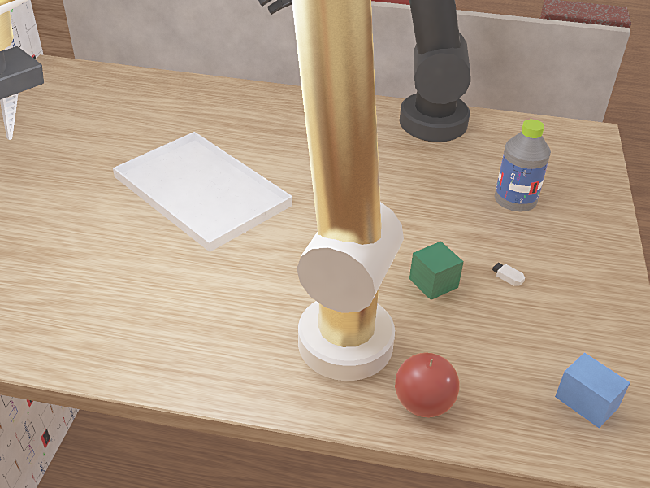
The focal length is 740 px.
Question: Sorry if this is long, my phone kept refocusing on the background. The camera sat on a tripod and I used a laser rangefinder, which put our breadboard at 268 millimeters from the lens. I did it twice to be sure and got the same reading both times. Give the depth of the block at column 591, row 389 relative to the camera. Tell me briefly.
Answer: About 812 millimeters from the camera.

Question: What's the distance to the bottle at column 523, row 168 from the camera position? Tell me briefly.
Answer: Roughly 1075 millimeters.

